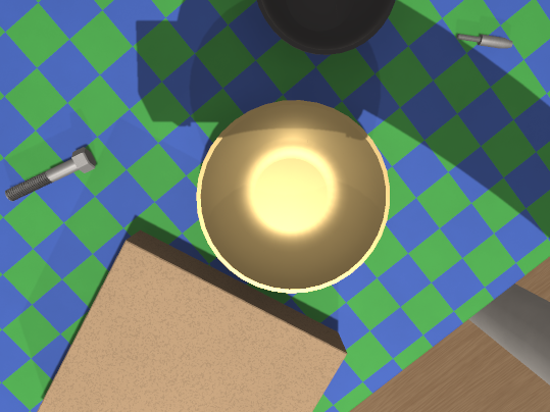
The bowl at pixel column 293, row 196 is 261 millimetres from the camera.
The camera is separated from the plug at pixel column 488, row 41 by 252 millimetres.
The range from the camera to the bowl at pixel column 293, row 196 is 261 millimetres.
